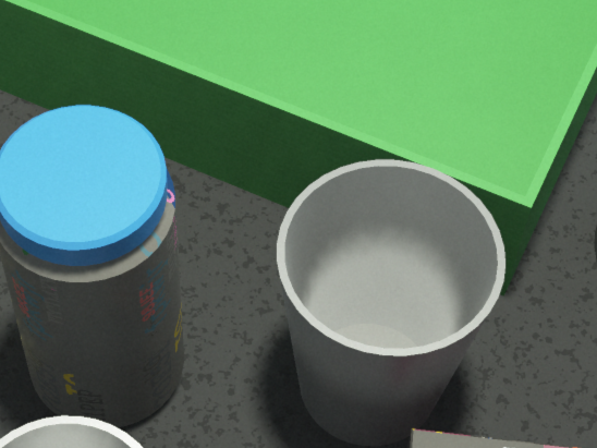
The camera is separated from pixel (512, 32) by 0.787 m.
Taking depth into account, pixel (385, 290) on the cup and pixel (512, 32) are 0.185 m apart.
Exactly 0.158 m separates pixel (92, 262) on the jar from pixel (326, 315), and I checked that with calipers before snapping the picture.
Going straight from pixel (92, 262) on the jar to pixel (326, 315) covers 0.158 m.
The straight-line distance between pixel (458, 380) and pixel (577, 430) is 0.056 m.
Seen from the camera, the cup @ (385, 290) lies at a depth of 0.673 m.
